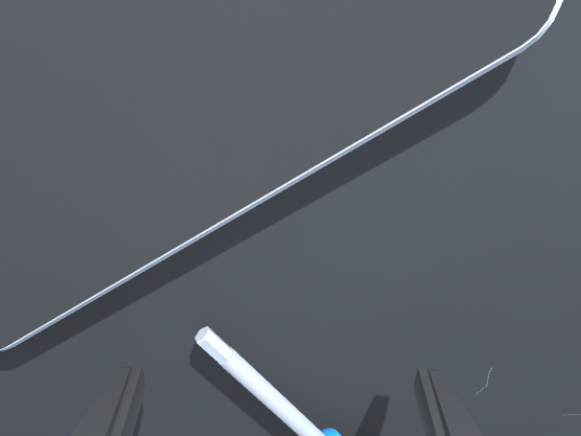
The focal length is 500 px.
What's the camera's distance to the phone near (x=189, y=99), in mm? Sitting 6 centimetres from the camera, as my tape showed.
60 mm.

